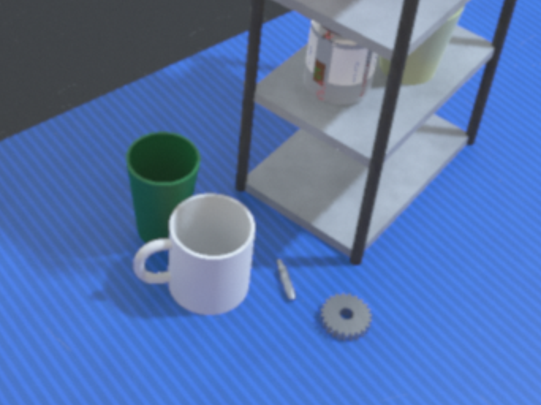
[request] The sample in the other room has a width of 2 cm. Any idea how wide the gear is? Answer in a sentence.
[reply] I'd estimate 4.9 cm.
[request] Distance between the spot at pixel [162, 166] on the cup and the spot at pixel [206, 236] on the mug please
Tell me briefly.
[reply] approx 8.5 cm
